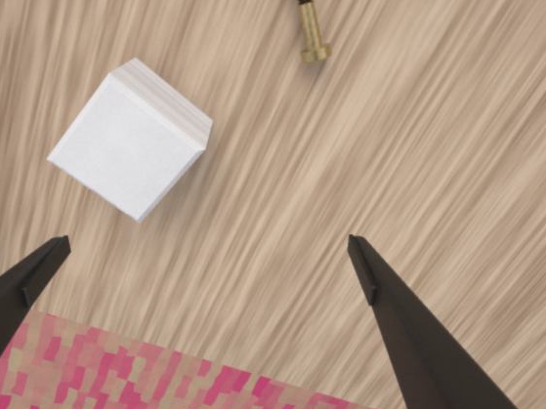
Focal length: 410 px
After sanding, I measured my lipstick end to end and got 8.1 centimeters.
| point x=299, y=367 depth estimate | 19.4 centimeters |
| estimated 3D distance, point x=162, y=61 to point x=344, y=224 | 8.8 centimeters |
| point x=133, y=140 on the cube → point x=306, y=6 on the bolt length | 6.2 centimeters |
